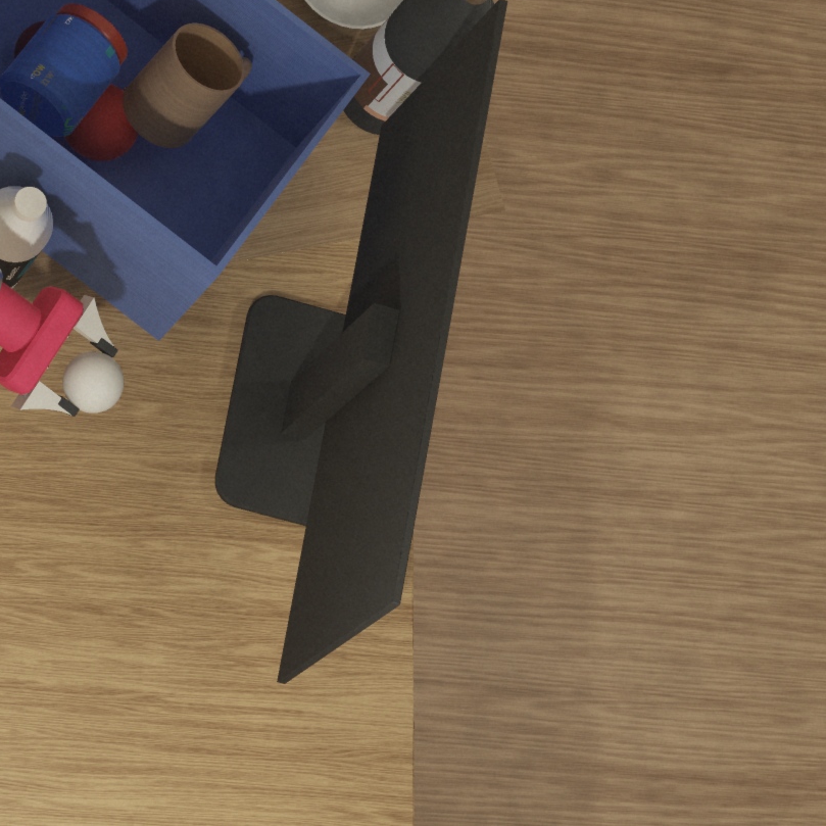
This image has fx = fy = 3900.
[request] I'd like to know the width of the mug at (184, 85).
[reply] Probably around 8 cm.
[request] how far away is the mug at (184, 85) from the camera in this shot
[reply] 370 cm.
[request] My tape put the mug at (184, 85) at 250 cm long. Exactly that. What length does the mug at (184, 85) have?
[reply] That 250 cm doesn't fit this picture. I'd estimate 12 cm.
